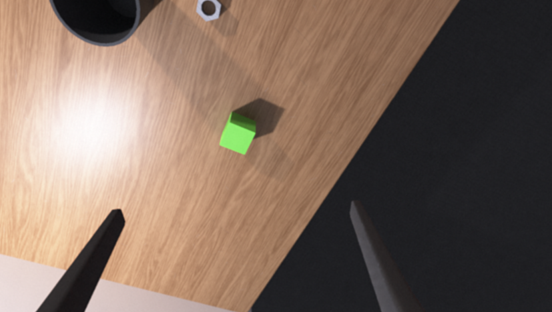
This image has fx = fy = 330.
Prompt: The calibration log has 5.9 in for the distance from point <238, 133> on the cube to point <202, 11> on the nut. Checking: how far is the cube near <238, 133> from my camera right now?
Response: 16.8 in

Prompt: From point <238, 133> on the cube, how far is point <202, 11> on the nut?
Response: 5.9 in

